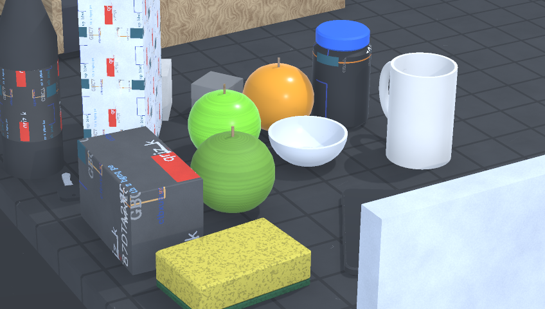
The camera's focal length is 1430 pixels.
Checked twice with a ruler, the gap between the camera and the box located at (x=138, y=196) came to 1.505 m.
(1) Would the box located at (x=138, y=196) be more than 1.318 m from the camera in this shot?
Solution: yep
